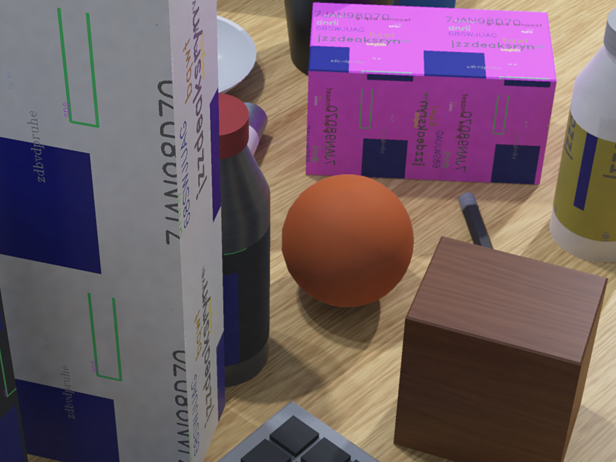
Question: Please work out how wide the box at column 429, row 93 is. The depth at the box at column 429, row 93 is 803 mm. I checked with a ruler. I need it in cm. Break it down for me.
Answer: Depth = 80.3 cm (from the question)
Opposite edges: (308, 88), (553, 99)
Apparent size = √((553 − 308)² + (99 − 88)²) = 245 px
Focal length ≈ 1500 px
Physical size = depth × apparent size ÷ focal length = 80.3 × 245 ÷ 1500 = 13.1 cm
